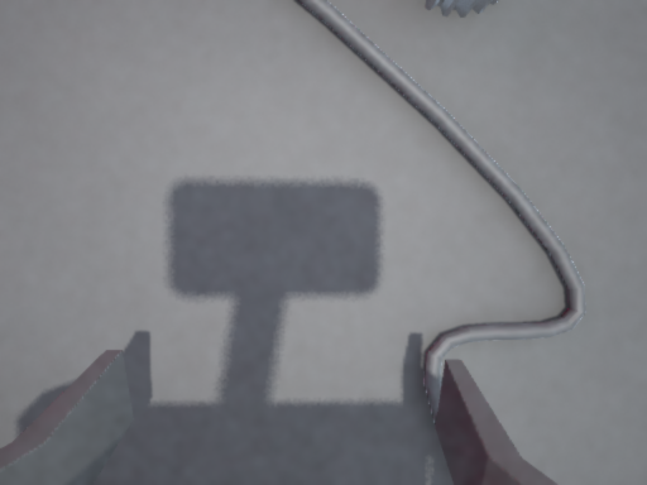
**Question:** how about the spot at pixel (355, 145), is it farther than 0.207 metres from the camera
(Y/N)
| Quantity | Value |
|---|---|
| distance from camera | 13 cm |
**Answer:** N

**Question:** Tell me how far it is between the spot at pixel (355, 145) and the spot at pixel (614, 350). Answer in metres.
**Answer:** 0.116 metres

